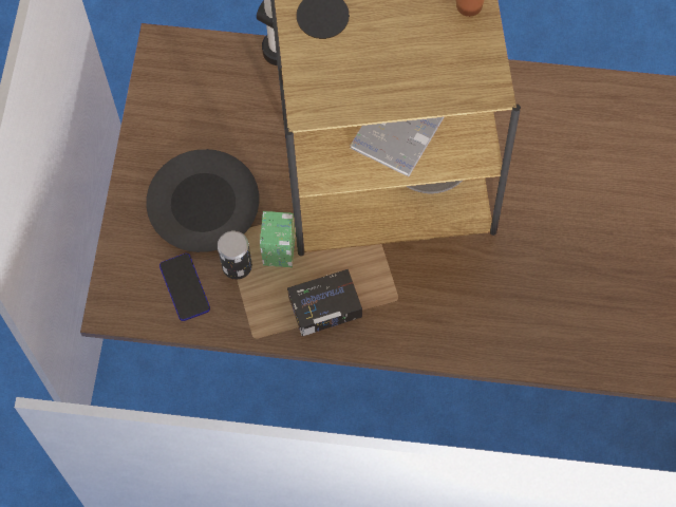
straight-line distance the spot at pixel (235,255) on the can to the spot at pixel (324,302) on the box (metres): 0.22
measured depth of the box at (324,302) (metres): 3.33
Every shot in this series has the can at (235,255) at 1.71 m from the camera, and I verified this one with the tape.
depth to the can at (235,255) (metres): 1.71
